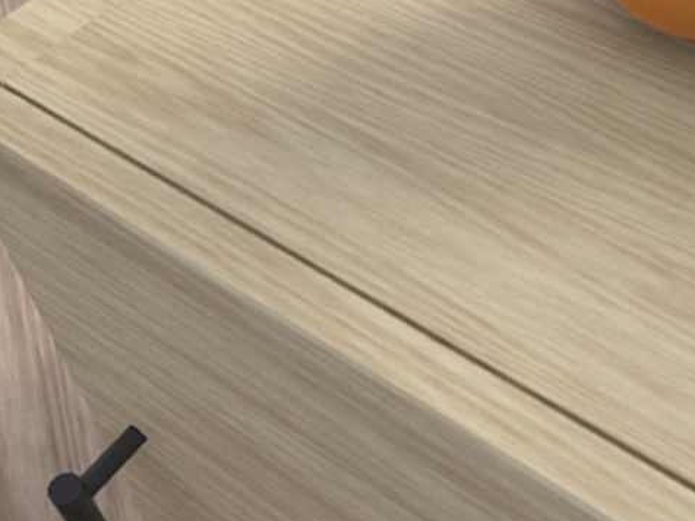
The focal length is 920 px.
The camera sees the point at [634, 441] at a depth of 163 mm.
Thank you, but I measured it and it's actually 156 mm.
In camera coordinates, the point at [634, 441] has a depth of 156 mm.
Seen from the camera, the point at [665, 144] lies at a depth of 199 mm.
